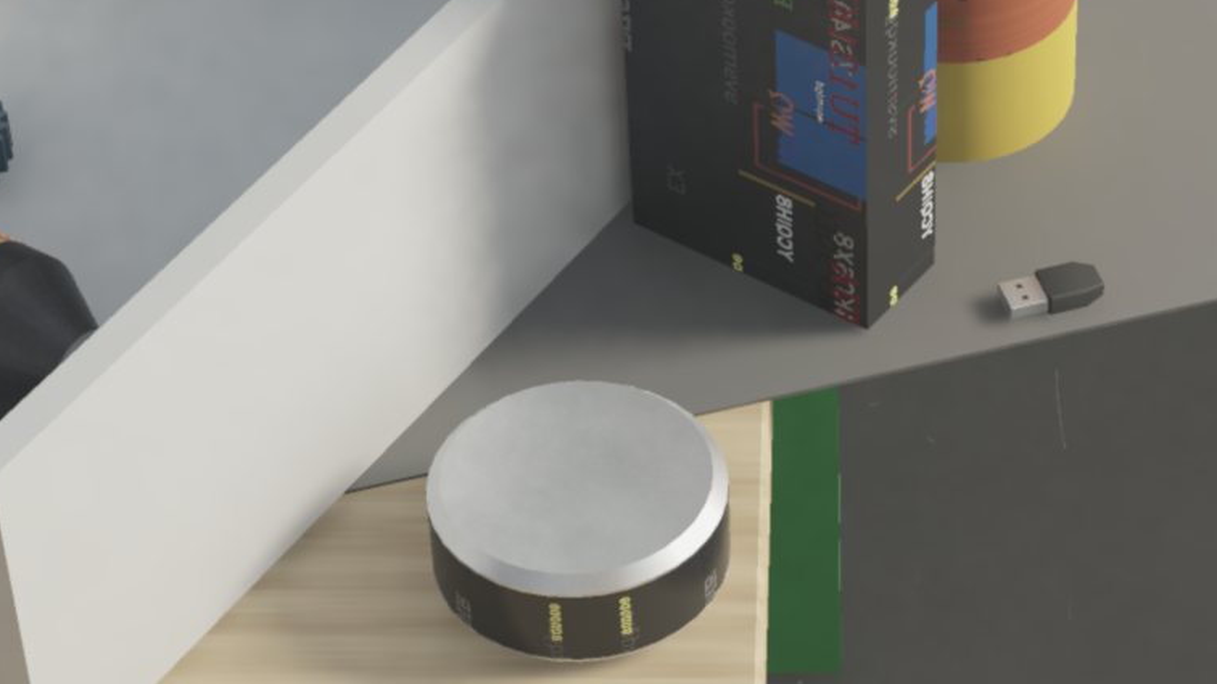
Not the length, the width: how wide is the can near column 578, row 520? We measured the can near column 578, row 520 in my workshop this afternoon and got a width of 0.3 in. Roughly 0.3ft. The 0.3 in figure must have the wrong number or unit.
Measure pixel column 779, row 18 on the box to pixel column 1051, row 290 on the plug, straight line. approximately 0.4ft
